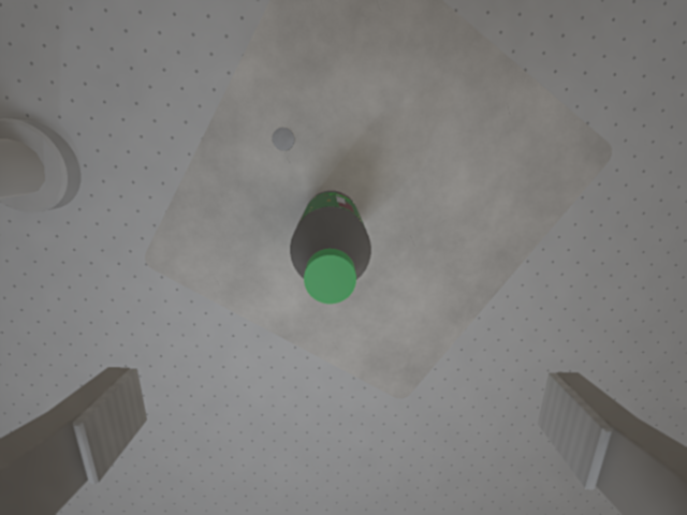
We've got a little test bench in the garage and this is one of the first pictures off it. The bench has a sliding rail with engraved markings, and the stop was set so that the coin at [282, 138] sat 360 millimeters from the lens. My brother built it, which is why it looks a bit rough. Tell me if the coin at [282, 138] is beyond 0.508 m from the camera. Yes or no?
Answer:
no
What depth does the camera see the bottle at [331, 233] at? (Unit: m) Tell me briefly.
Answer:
Relative to the camera, the bottle at [331, 233] sits at a depth of 0.227 m.
